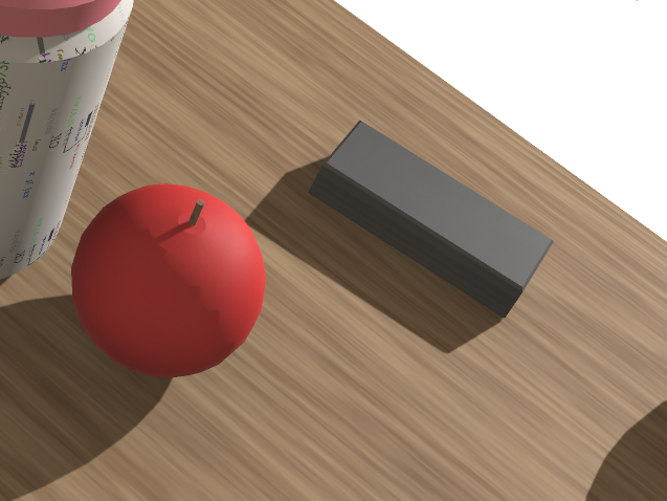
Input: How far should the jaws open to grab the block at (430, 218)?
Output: about 37 millimeters
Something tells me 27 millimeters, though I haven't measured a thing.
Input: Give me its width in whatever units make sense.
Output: about 37 millimeters
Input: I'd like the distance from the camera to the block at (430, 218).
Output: about 596 millimeters
